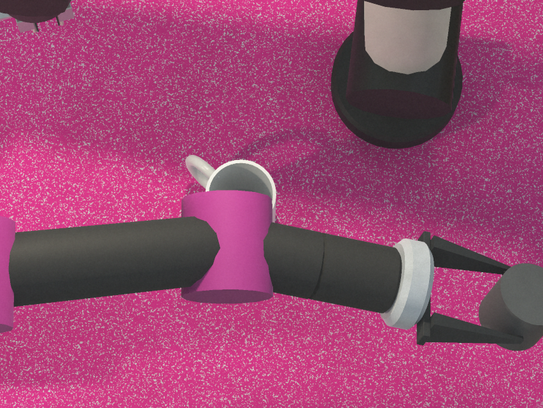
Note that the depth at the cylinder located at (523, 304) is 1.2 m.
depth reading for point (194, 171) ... 1.5 m
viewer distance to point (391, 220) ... 1.5 m
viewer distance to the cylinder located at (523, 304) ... 1.2 m
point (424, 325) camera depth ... 1.2 m
